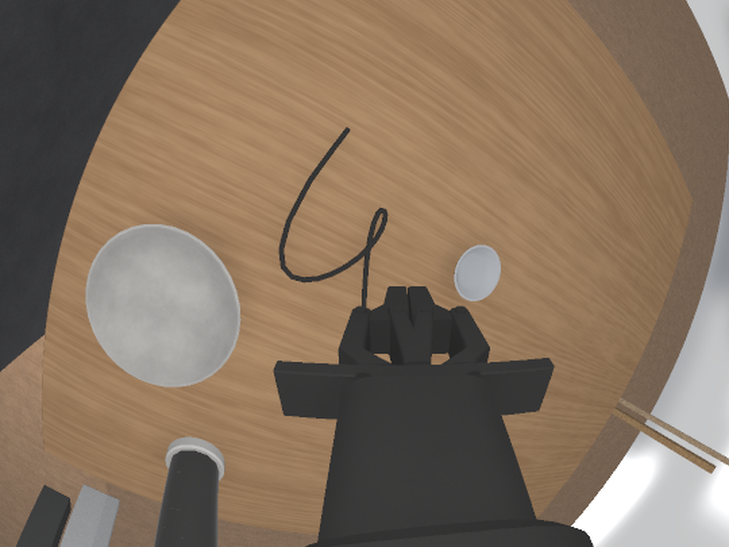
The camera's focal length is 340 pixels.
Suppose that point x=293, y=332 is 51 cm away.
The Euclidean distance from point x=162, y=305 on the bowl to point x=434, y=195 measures 45.5 cm.
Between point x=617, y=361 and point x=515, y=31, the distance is 99.3 cm.
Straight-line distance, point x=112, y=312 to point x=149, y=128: 26.6 cm.
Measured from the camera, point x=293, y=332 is 51 cm away.
